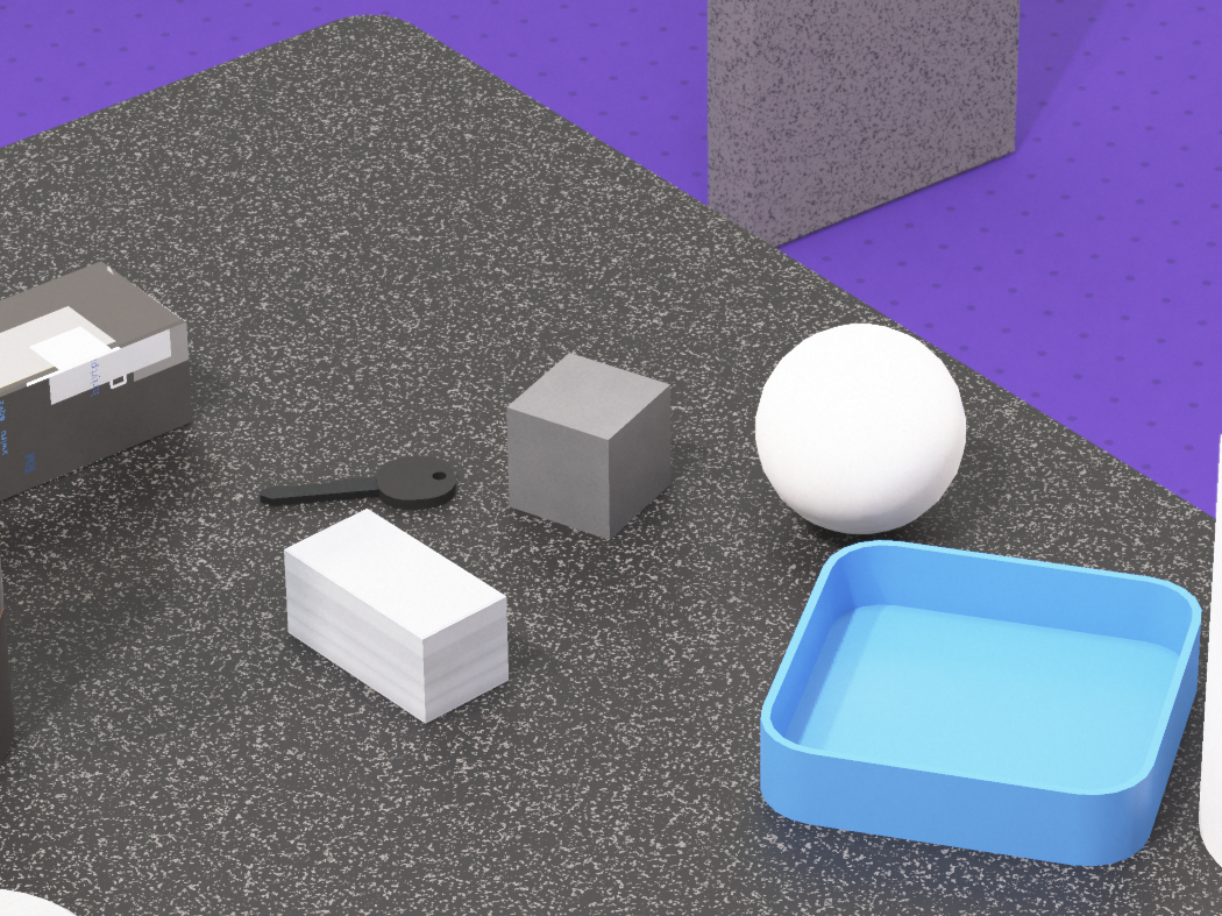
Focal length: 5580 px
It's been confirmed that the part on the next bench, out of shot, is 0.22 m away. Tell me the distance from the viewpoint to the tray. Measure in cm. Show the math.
Real span ≈ 10.4 cm
Edges: (778, 669), (1182, 732)
Apparent span = √((1182 − 778)² + (732 − 669)²) = 409 px
Depth = focal length × real span / apparent span = 5580 × 10.4 / 409 = 141.9 cm
